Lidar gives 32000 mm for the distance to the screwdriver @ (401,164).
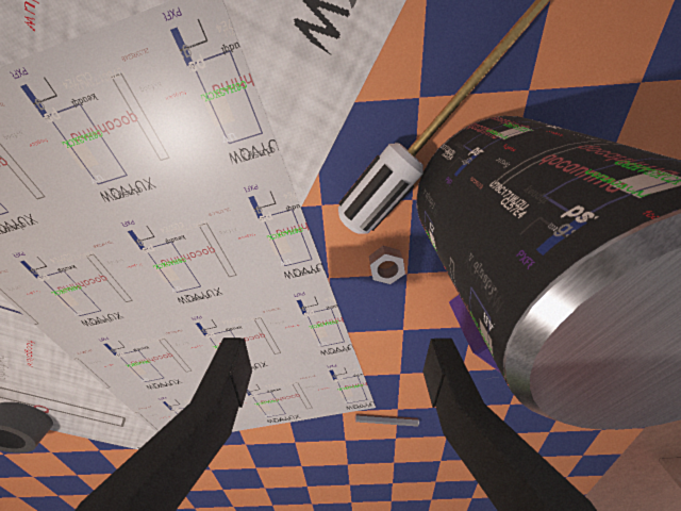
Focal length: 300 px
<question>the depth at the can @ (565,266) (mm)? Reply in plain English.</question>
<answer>Somewhere near 64 mm.</answer>
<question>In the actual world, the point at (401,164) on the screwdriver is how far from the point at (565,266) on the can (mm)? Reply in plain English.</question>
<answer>Looks like 85 mm.</answer>
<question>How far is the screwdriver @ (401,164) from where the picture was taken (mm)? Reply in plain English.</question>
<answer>32000 mm can't be right. It looks like about 134 mm.</answer>
